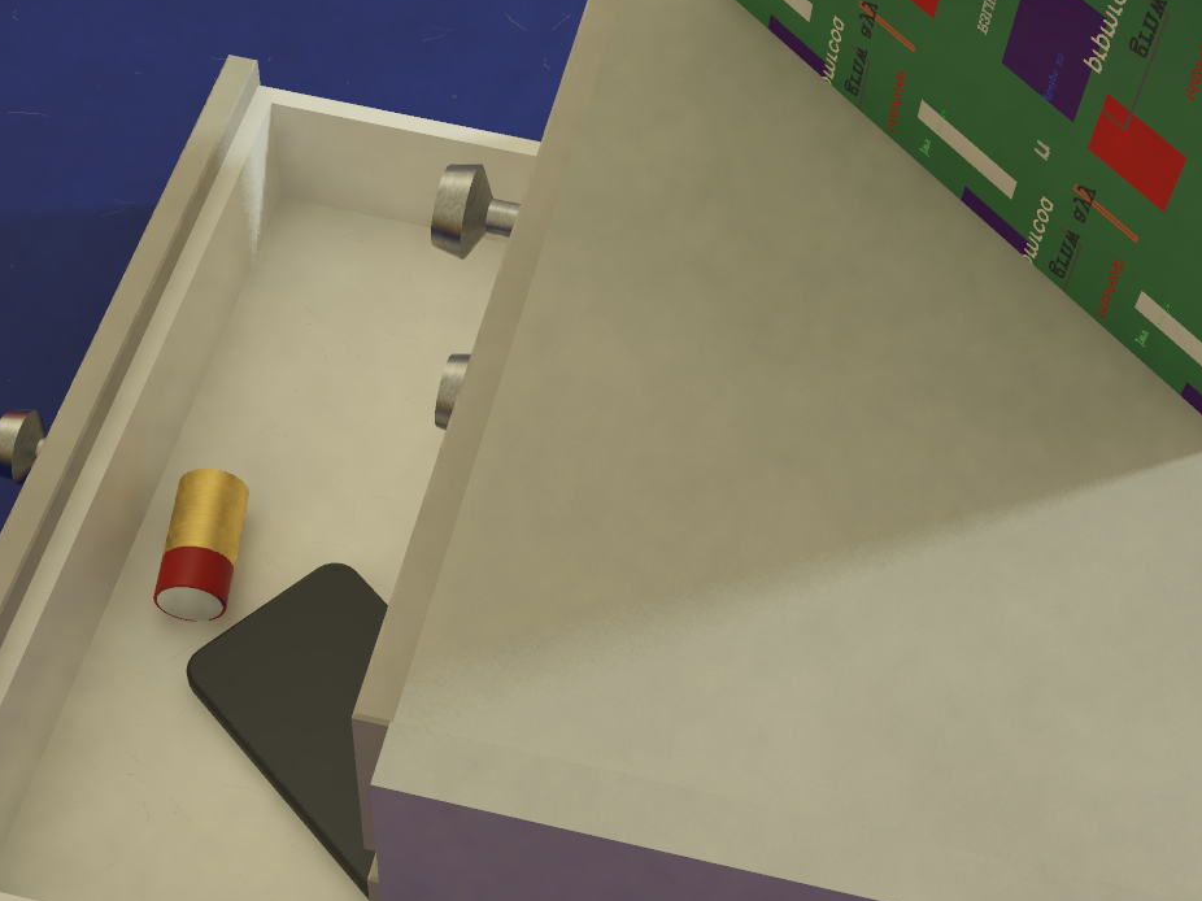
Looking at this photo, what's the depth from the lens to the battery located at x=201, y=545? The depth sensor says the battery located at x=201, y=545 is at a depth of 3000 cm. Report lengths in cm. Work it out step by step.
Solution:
3000 cm can't be right, so I'll go by the picture.
Physical size ~ 2.5 cm
Edges: (168, 537), (236, 552)
Size in the image = sqrt((236 - 168)**2 + (552 - 537)**2) = 70 px
Focal length ~ 2020 px
Depth = focal length * physical size / size in the image = 2020 * 2.5 / 70 = 72.1 cm
